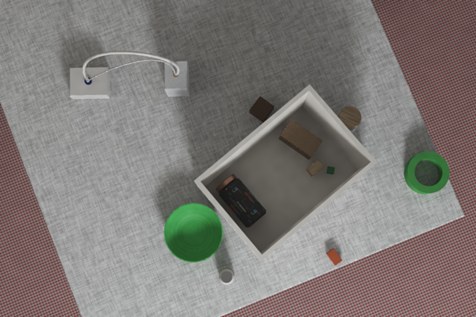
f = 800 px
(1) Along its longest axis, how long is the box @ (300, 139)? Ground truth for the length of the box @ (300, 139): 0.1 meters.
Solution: 0.1 meters.
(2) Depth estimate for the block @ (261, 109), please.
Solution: 2.14 meters.
